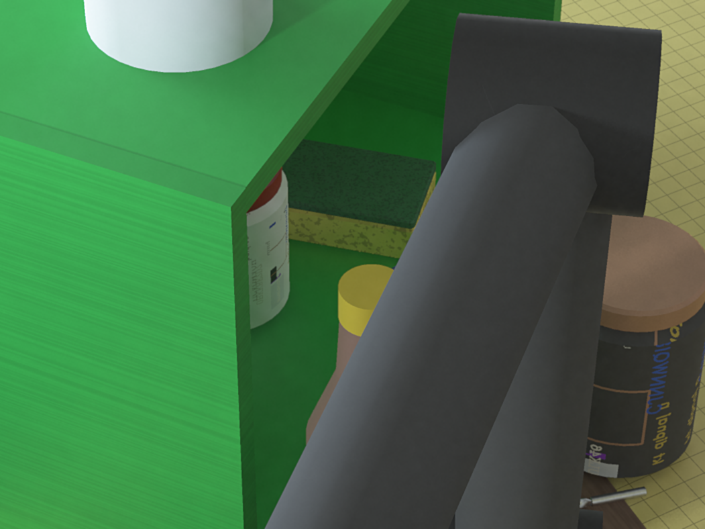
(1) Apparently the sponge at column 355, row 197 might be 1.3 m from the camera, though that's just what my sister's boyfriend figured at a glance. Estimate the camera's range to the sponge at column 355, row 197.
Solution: 1.297 m
